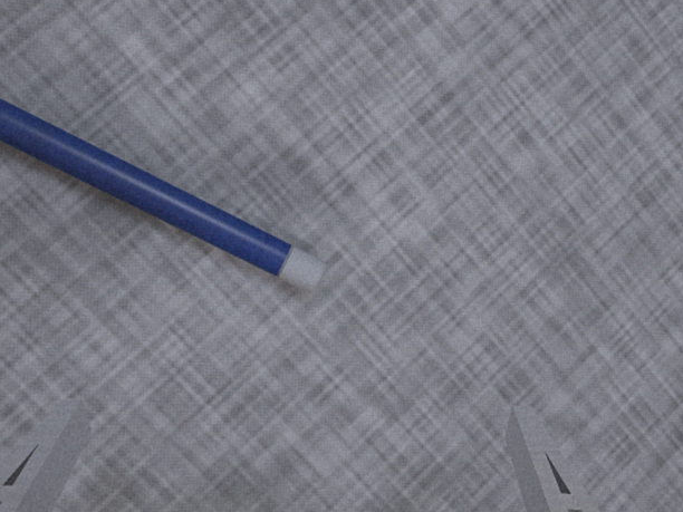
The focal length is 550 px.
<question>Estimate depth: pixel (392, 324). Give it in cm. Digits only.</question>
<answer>21.2</answer>
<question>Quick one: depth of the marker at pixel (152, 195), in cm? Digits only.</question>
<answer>18.5</answer>
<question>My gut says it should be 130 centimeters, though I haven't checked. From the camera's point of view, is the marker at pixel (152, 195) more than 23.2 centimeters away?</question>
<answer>No</answer>
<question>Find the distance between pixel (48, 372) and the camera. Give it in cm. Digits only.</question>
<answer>19.4</answer>
